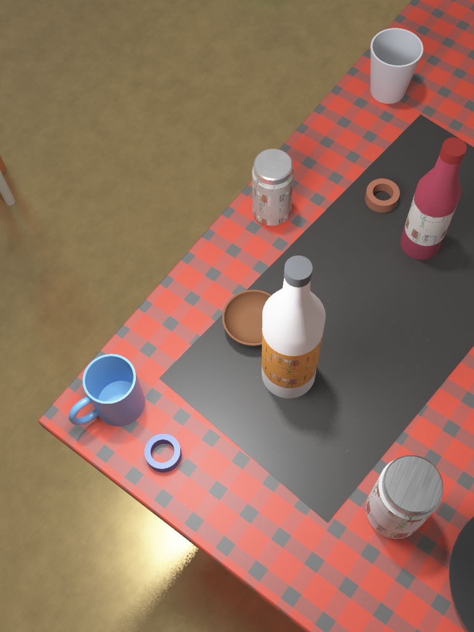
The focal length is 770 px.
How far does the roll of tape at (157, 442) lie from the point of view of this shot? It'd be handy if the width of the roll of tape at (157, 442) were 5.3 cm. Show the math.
Physical span ≈ 4.7 cm
Endpoints: (145, 458), (179, 447)
Apparent span = √((179 - 145)² + (458 - 447)²) = 36 px
Distance from the camera = focal length · physical span / apparent span = 770 · 4.7 / 36 = 100.5 cm
